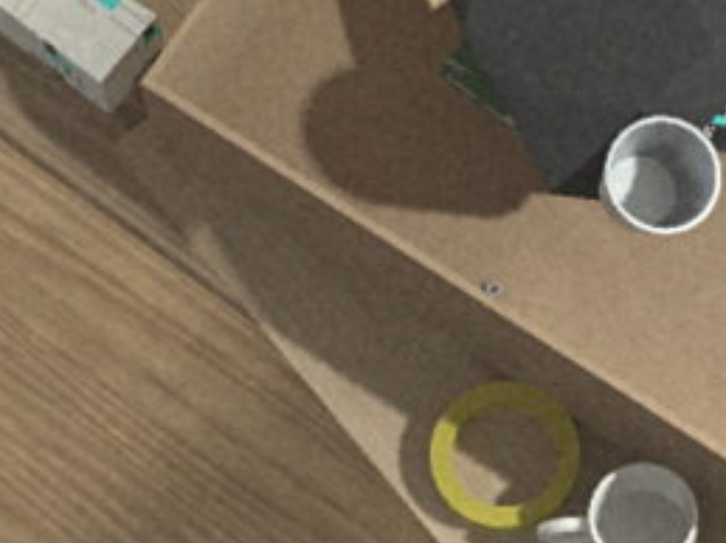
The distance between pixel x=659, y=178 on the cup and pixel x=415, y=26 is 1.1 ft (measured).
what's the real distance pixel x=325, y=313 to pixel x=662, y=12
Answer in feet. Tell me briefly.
1.5 ft
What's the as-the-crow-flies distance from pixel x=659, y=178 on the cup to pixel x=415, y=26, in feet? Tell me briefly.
Using the given value, 1.1 ft.
